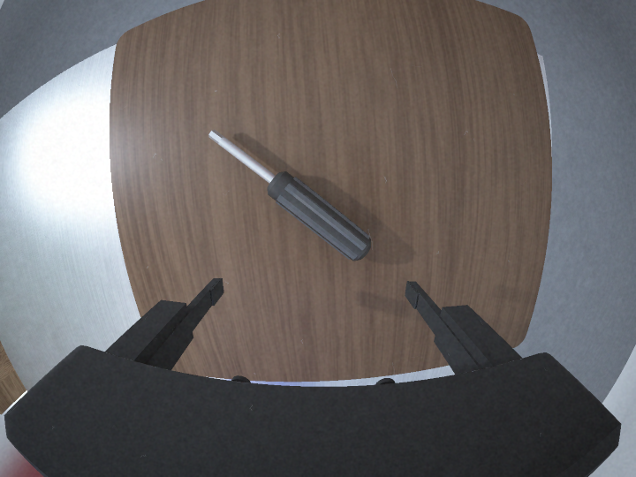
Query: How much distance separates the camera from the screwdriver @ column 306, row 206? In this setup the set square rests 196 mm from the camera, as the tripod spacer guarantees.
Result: ~159 mm
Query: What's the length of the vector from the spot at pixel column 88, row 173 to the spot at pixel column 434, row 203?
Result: ~306 mm
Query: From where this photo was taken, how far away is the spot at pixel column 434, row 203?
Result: ~177 mm
